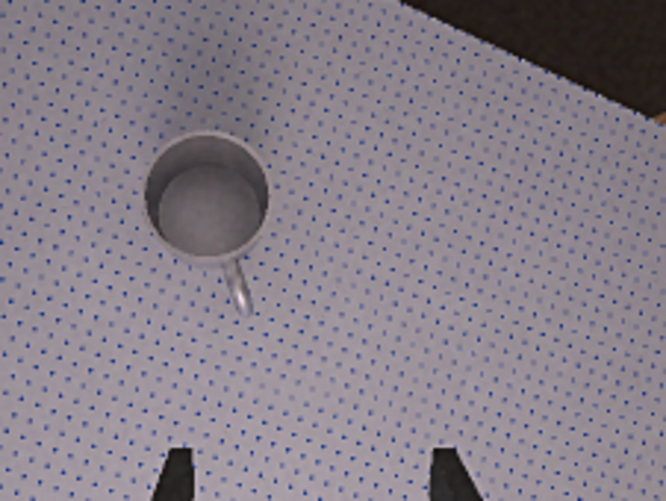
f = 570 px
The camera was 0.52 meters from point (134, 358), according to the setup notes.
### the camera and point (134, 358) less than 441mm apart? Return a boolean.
false

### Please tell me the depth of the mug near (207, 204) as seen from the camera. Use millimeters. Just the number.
541

